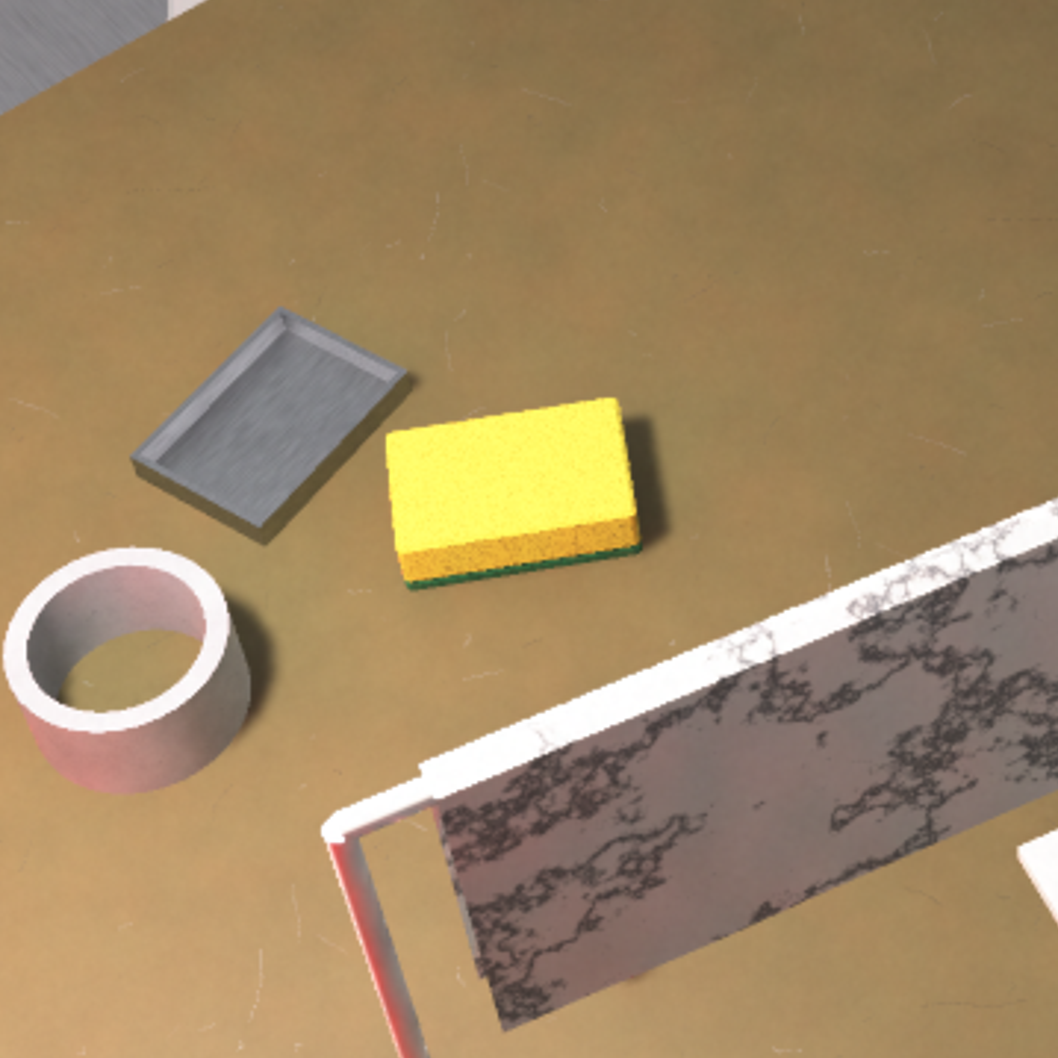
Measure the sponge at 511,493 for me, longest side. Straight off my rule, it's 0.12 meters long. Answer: 0.12 meters.
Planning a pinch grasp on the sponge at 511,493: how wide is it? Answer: 0.08 meters
